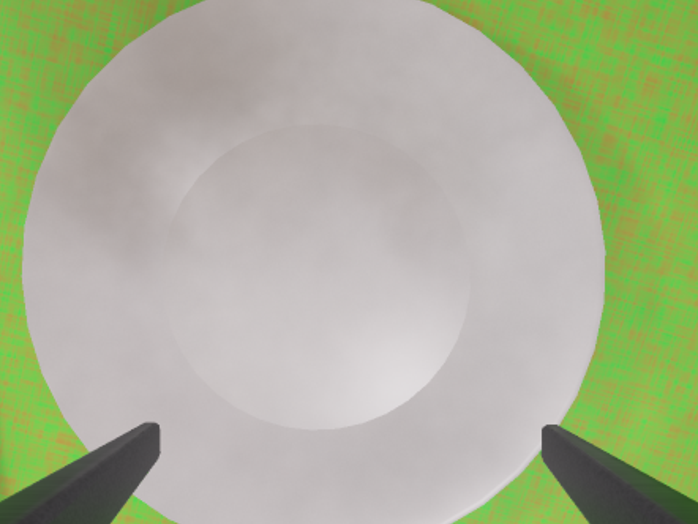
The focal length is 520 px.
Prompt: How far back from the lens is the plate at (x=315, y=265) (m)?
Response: 0.238 m

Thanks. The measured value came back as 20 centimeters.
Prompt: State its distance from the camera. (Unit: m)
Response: 0.2 m

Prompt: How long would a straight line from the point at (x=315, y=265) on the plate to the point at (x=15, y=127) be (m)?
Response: 0.125 m

